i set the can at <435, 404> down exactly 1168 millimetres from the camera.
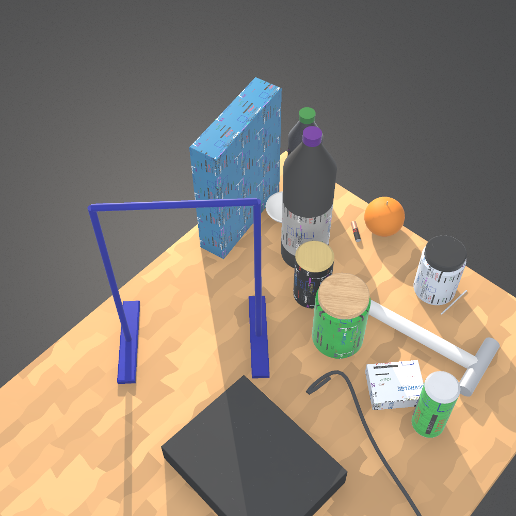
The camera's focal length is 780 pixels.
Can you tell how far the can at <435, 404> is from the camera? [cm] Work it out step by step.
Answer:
Distance ≈ 116.8 cm (from the question)
Answer: 116.8 cm
